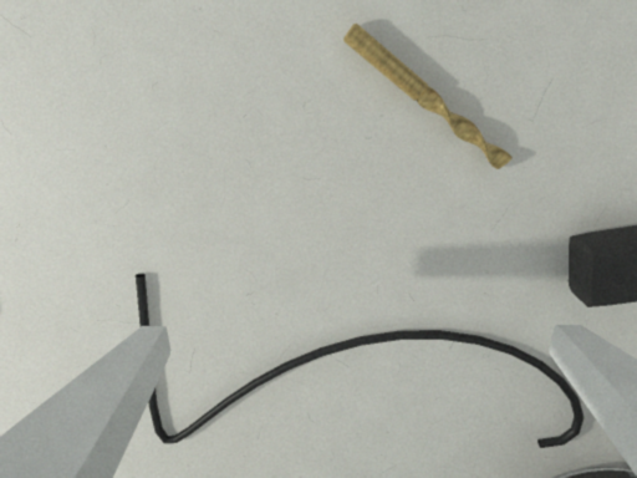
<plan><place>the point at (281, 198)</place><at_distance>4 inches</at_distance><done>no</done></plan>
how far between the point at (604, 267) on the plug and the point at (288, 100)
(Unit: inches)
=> Estimated: 4.3 inches.
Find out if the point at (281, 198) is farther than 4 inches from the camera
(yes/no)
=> Yes.
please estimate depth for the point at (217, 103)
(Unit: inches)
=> Around 5.2 inches.
